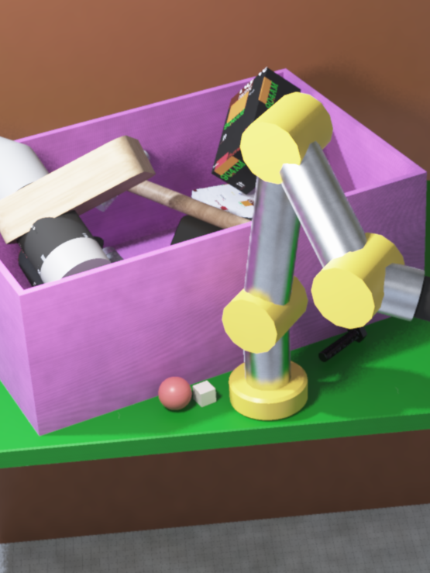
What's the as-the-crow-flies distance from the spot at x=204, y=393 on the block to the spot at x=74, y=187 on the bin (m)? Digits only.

0.3

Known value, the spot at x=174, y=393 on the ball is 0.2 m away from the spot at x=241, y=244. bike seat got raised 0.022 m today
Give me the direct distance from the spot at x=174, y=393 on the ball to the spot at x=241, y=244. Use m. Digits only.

0.2

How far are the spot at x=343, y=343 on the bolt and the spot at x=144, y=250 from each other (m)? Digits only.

0.4

